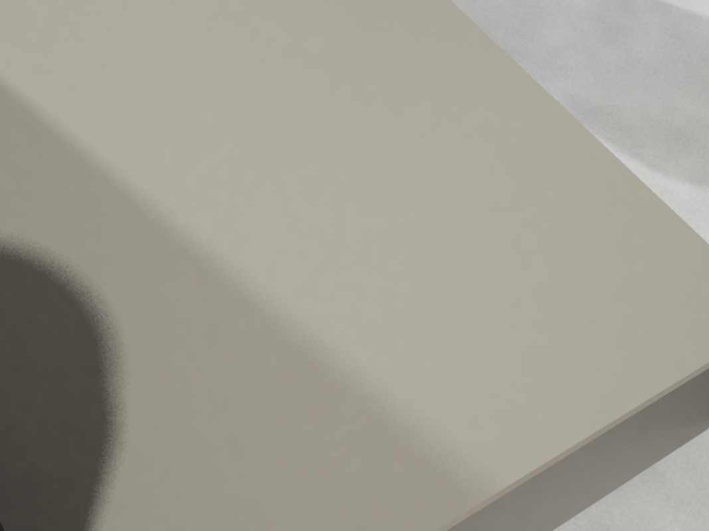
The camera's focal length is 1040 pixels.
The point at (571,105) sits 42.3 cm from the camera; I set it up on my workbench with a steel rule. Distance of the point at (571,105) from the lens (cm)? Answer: 42.3 cm
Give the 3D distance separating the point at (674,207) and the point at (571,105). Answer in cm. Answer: 6.2 cm
